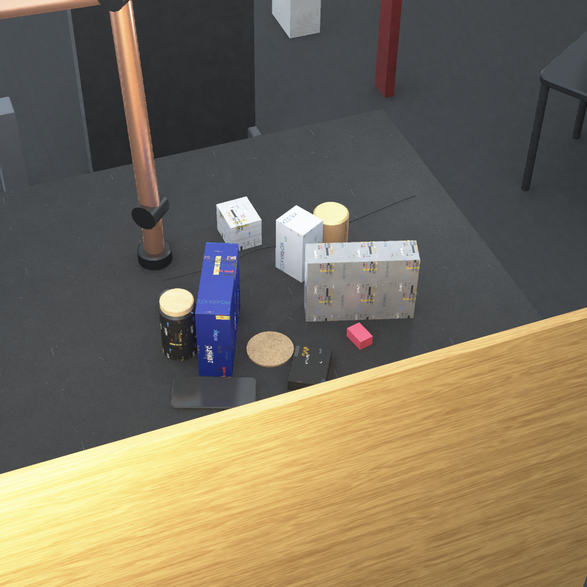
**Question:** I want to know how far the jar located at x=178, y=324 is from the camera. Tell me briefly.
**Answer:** The jar located at x=178, y=324 is at a depth of 2.14 m.

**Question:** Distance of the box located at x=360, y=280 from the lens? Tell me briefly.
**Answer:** Measured from the camera, the box located at x=360, y=280 is 2.22 m away.

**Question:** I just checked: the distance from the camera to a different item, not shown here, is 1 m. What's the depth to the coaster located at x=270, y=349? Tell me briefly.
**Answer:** The coaster located at x=270, y=349 has a depth from the camera of 2.23 m.

